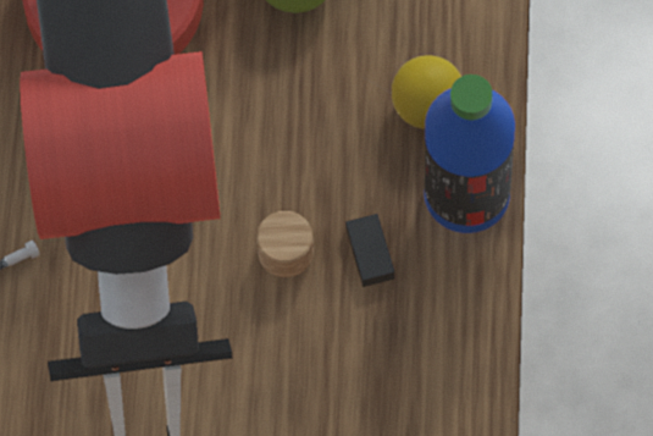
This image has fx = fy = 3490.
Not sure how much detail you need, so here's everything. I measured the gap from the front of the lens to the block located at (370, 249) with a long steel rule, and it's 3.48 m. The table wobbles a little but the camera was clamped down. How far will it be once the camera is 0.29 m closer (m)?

3.19 m.

